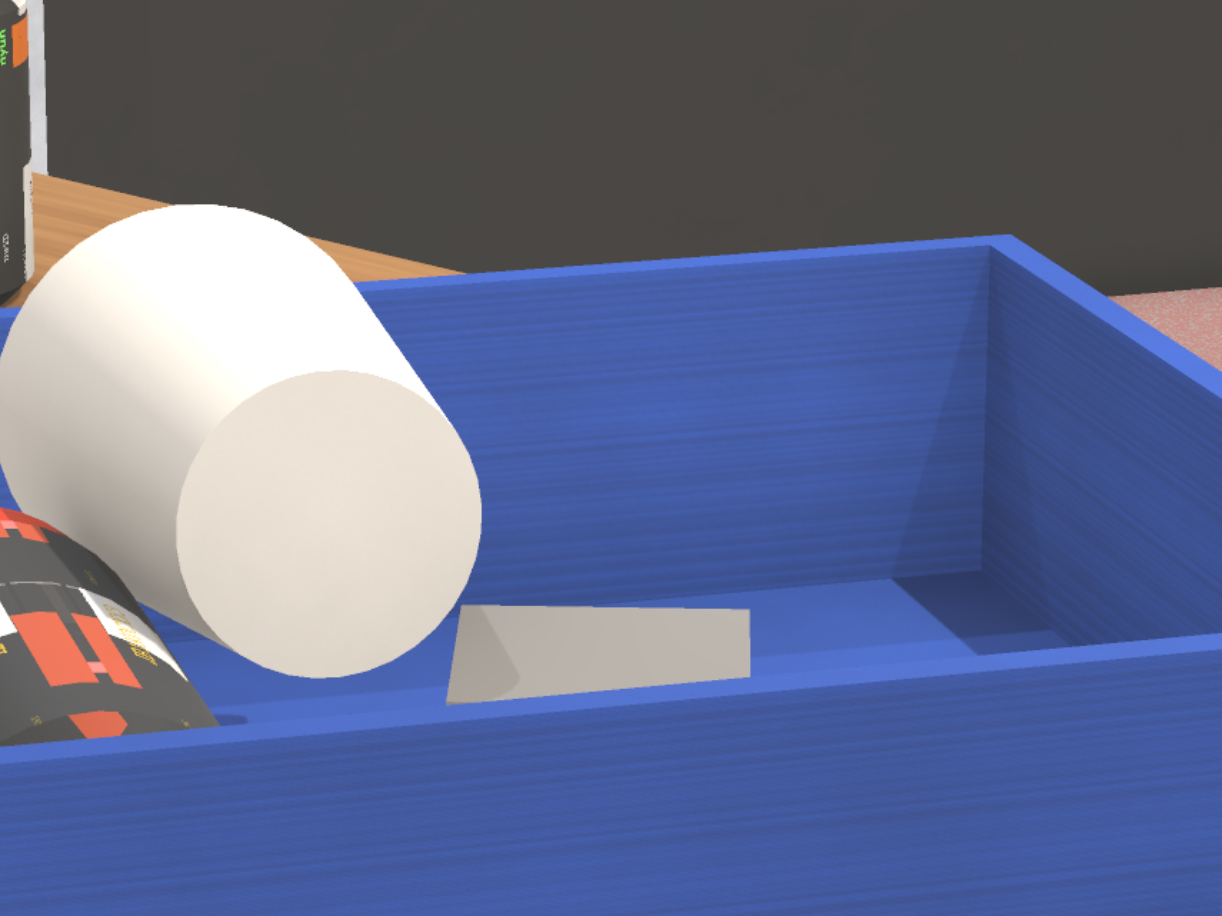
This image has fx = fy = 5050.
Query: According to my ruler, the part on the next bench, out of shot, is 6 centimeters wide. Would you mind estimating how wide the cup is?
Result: 7.1 centimeters or so.
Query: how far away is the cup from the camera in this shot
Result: About 86.4 centimeters.
